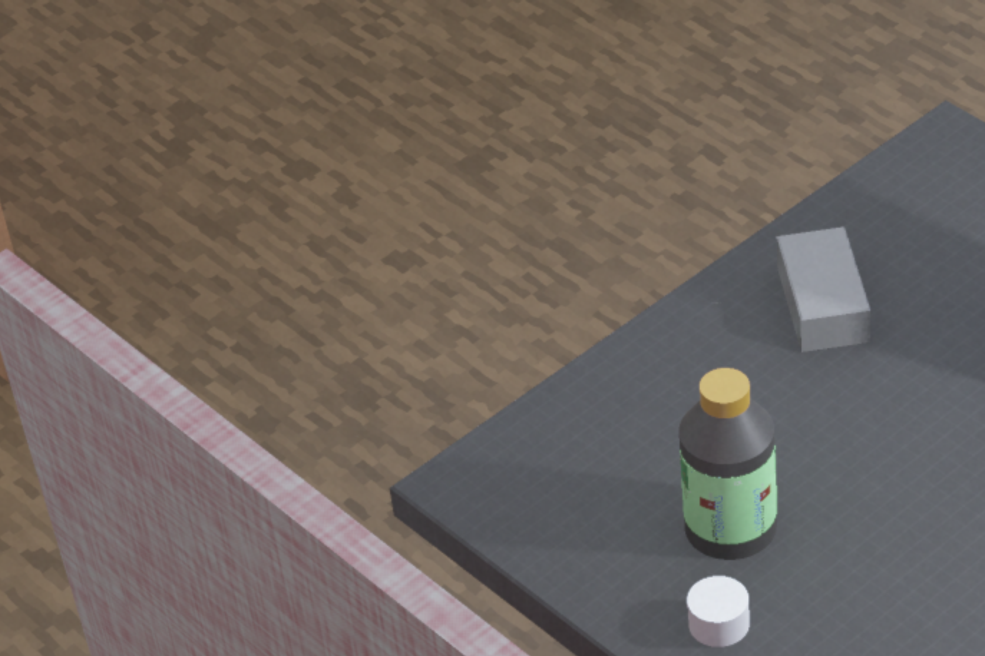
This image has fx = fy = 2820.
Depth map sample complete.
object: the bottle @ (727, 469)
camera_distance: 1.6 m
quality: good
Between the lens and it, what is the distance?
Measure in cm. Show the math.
Depth ≈ 160.0 cm (given)
So the depth is 160.0 cm.
